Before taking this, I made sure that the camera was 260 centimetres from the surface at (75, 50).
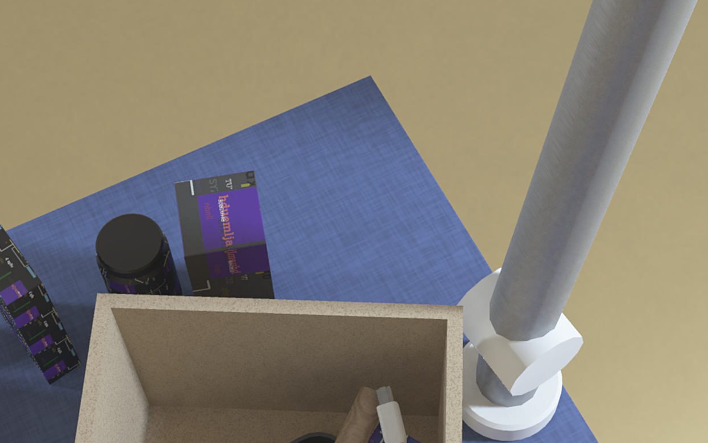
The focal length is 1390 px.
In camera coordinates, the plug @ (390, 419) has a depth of 115 centimetres.
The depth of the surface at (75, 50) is 260 centimetres.
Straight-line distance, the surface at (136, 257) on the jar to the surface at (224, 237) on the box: 12 centimetres.
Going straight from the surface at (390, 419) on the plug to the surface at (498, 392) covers 16 centimetres.
